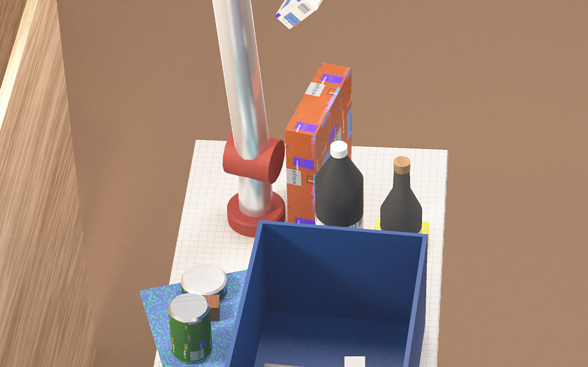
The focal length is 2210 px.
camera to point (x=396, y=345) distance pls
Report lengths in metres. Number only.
3.98

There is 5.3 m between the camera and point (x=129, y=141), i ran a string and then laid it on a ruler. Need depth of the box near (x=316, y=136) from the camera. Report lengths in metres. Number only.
3.92

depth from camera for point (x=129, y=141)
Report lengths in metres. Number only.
5.3

